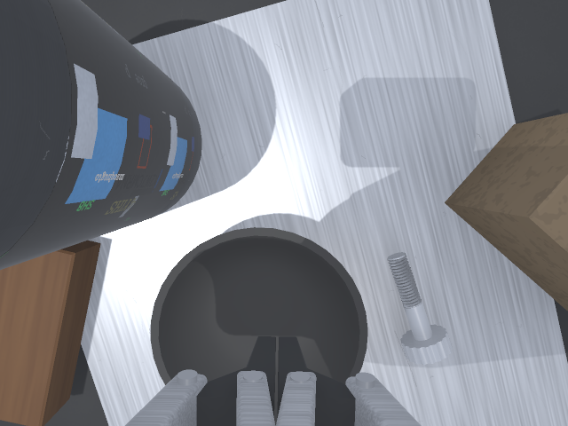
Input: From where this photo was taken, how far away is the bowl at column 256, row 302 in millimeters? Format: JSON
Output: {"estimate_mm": 170}
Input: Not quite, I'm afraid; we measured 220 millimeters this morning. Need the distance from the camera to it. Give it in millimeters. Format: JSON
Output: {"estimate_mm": 220}
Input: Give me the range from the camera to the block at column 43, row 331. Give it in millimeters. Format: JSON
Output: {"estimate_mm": 196}
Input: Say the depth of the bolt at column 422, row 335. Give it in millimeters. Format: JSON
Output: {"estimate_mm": 210}
